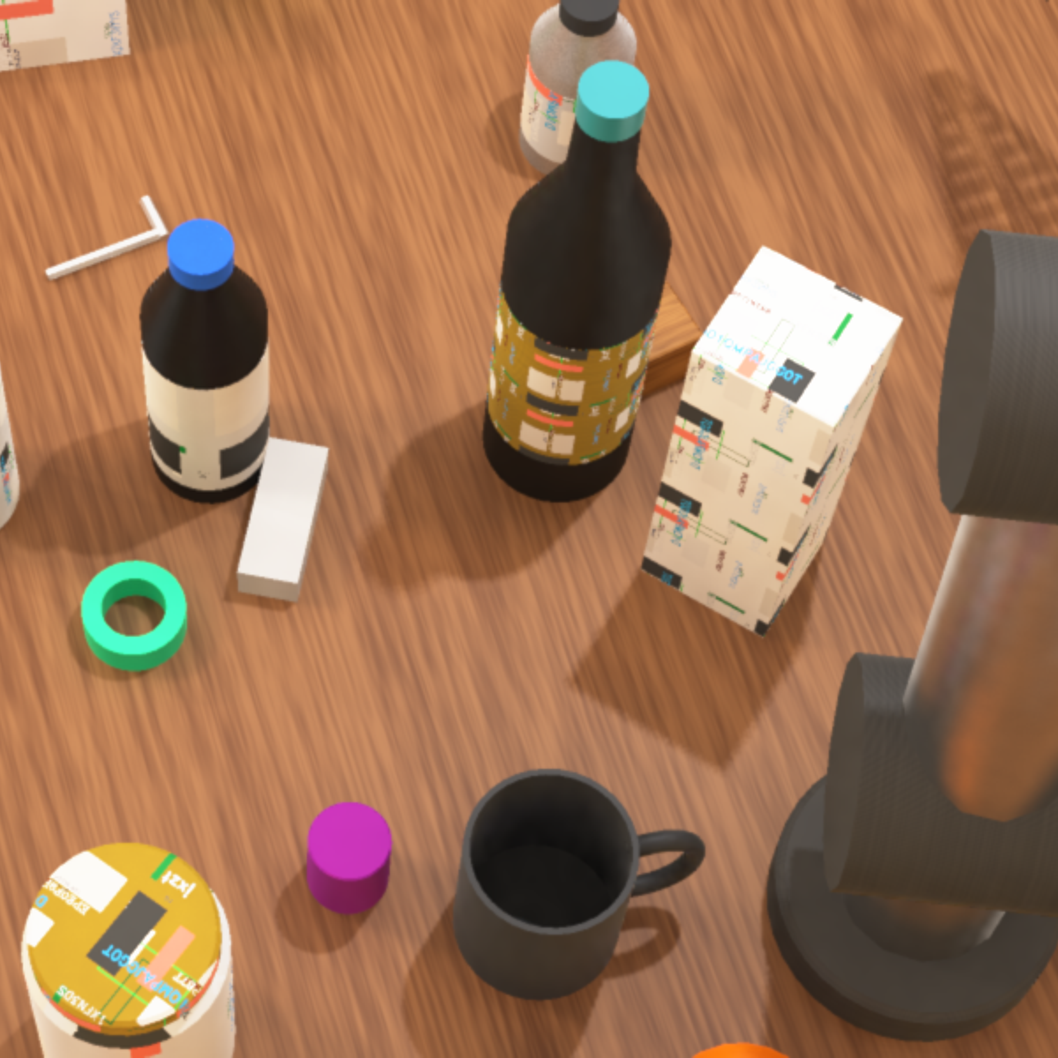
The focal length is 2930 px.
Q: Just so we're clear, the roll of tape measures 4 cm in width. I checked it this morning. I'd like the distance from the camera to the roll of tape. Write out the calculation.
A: True span ≈ 4.0 cm (your figure)
Opposite edges: (83, 623), (186, 608)
Span in pixels = √((186 - 83)² + (623 - 608)²) = 104 px
Depth = focal length × true span / span in pixels = 2930 × 4.0 / 104 = 112.7 cm
